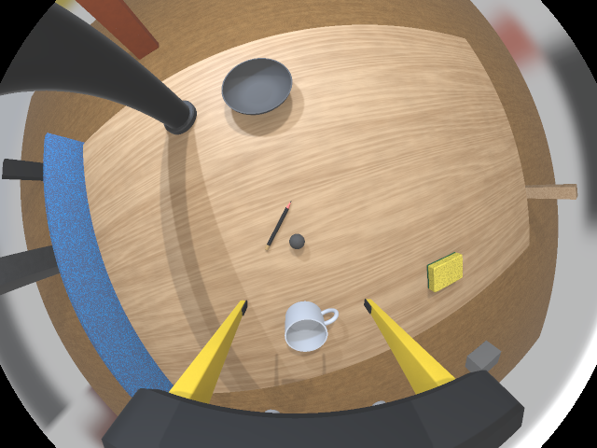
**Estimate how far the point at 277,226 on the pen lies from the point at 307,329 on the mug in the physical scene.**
27cm

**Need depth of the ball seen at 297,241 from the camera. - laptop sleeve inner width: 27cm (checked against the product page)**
41.6cm

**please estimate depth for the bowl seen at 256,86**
40.9cm

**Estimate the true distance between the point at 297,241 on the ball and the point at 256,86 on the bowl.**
37.8cm

